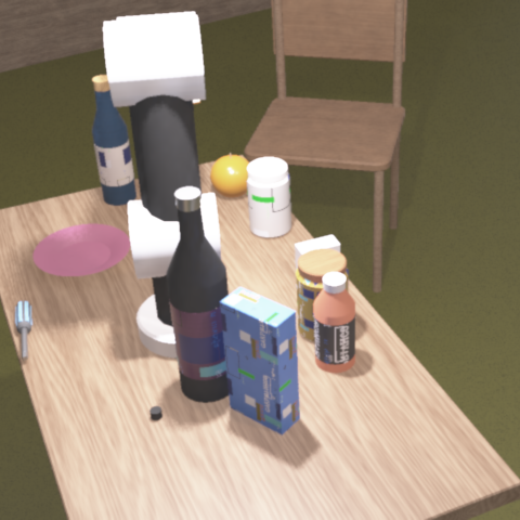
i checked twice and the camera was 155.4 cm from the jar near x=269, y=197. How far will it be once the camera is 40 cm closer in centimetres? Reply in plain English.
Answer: That comes to 115.4 cm.
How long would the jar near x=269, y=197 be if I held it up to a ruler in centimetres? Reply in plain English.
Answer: The longest visible dimension of the jar near x=269, y=197 is 13.4 cm.
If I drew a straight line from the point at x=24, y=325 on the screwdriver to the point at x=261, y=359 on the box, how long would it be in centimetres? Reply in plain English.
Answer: Measured point to point, the point at x=24, y=325 on the screwdriver and the point at x=261, y=359 on the box are 42.4 cm apart.
